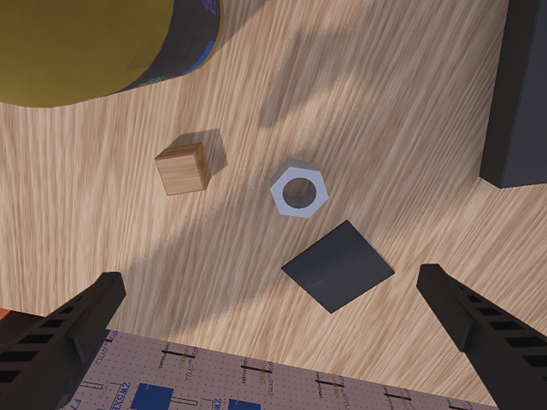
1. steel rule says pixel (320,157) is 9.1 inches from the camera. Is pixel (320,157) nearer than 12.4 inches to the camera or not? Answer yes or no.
yes
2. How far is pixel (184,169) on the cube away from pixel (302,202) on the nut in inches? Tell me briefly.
I get 3.5 inches.
